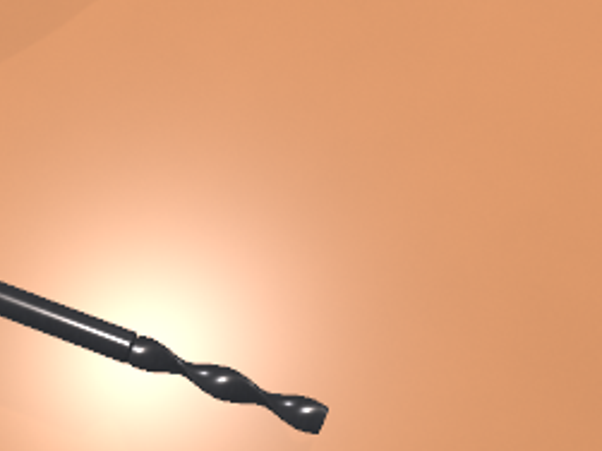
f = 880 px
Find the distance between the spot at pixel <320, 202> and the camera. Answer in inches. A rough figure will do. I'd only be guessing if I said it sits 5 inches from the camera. I'd say 7 inches.
